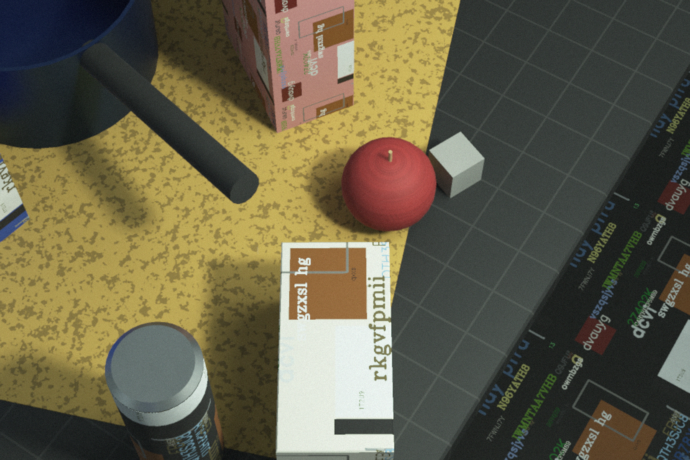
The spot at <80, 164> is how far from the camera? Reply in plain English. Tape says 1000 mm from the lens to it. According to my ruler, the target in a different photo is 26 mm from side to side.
That's 1000 mm.

